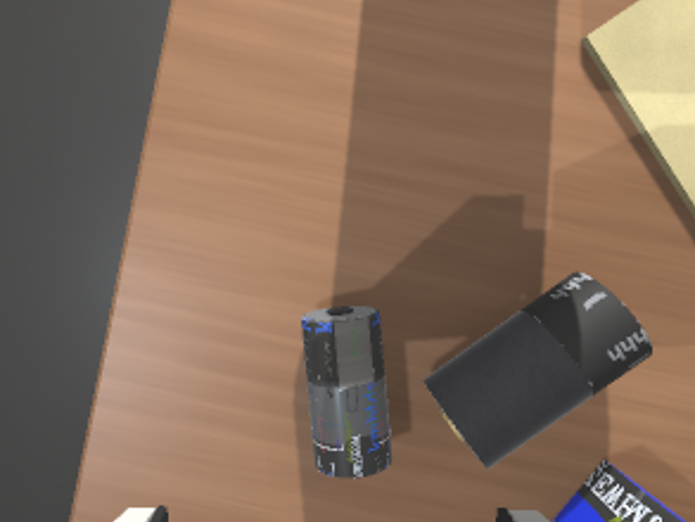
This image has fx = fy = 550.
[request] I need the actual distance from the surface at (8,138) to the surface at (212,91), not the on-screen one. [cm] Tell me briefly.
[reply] Looks like 105.9 cm.
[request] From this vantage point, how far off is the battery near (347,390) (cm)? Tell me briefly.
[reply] 16.9 cm, roughly.
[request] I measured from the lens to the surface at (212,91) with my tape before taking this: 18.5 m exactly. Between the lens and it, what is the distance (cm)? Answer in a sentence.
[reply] Roughly 18.5 cm. The 18.5 m figure must have the wrong number or unit.
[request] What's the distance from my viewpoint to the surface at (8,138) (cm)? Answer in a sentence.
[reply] It's roughly 102.1 cm from the lens.
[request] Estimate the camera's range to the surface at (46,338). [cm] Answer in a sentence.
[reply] It's about 105.7 cm away.
